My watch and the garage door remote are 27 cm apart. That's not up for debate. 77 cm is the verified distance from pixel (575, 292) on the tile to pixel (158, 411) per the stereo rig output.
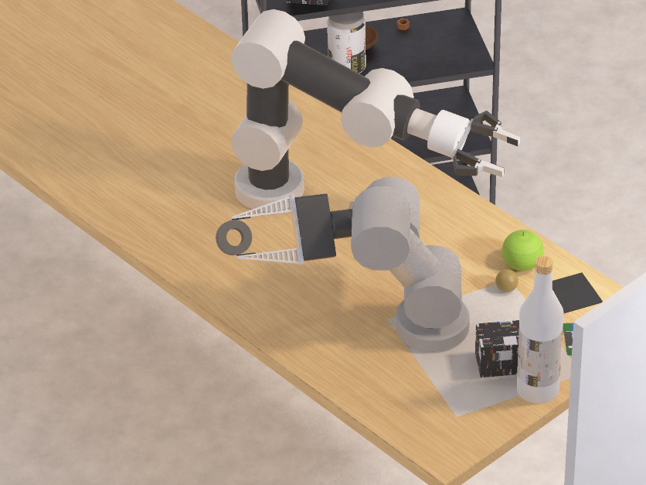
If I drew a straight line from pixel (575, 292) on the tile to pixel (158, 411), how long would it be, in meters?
0.77

